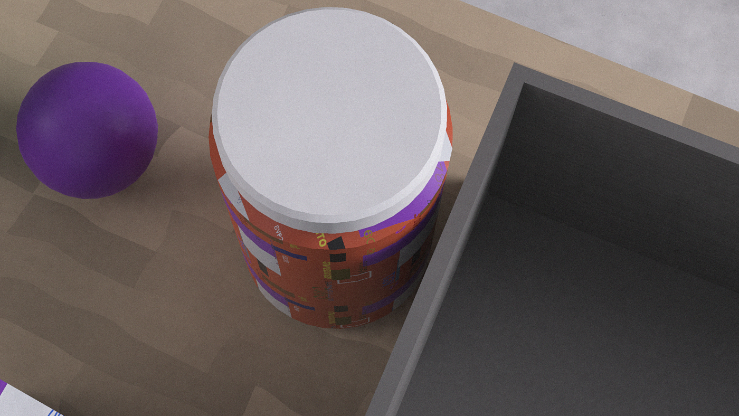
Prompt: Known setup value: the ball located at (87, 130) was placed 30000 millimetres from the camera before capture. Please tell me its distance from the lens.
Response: It looks closer to 450 millimetres, so I'd double-check that 30000 millimetres.

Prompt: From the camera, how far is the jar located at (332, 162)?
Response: 352 millimetres.

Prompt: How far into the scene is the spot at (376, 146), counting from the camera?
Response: 354 millimetres.

